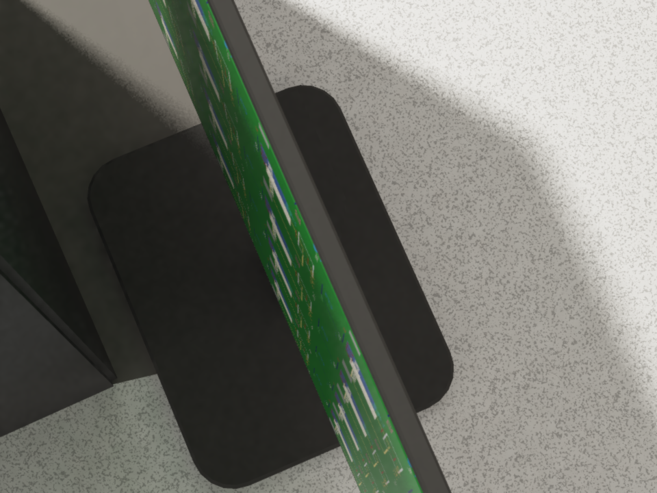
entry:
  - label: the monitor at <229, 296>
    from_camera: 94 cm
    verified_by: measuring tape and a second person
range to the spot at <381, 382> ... 51 cm
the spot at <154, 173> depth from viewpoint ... 95.5 cm
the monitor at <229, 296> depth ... 94 cm
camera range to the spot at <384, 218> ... 95.2 cm
